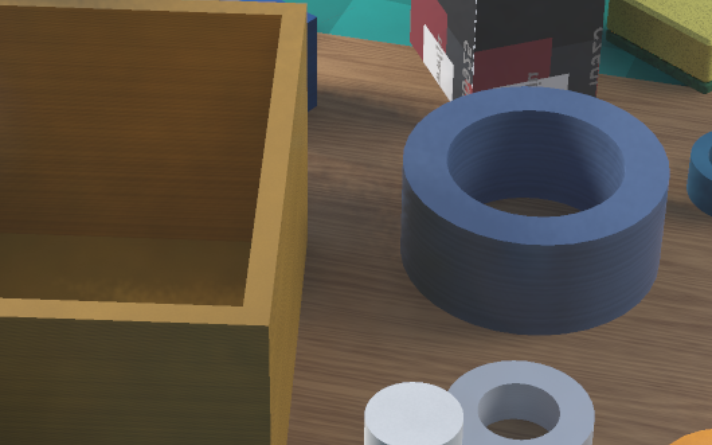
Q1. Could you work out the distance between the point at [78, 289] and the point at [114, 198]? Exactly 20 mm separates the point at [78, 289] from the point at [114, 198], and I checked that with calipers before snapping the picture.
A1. I get 20 mm.

